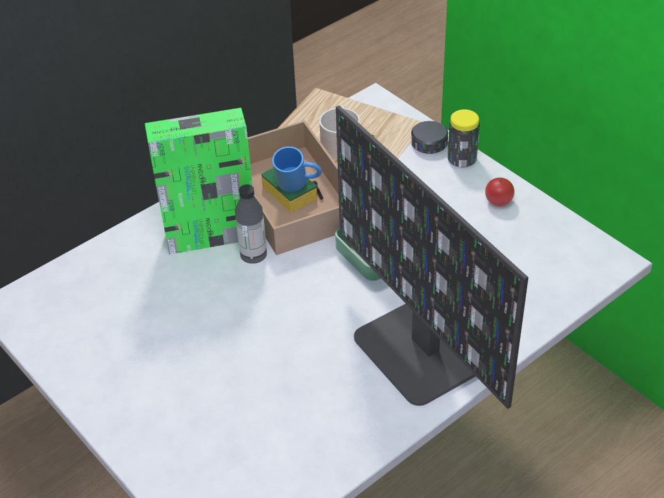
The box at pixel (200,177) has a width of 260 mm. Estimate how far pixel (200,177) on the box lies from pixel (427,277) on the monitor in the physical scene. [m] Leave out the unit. 0.74
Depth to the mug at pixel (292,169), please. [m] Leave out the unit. 3.34
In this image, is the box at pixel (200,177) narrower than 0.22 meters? no
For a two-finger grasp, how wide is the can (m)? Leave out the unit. 0.11
